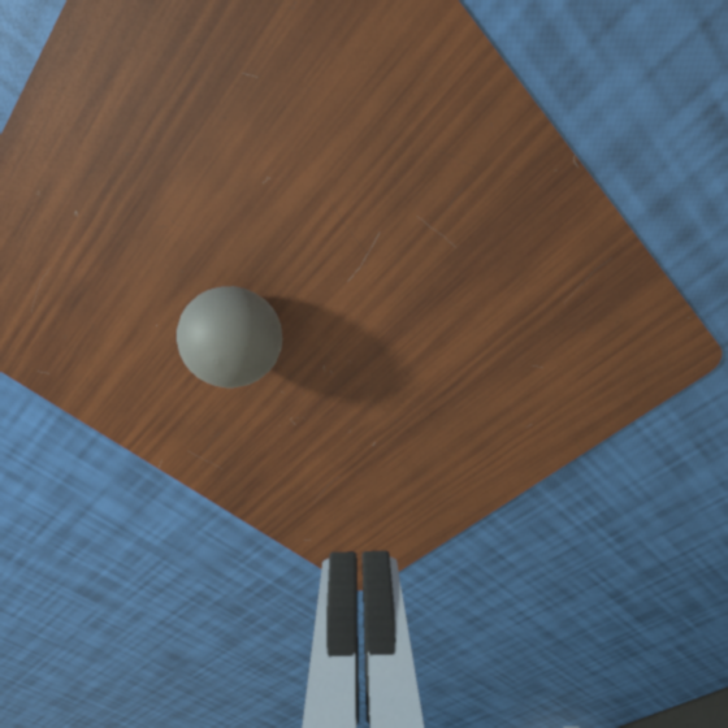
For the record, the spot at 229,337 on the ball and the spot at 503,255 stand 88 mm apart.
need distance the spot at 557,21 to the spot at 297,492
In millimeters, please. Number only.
181
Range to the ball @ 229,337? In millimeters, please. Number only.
126
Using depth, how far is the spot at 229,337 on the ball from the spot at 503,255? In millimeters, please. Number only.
88
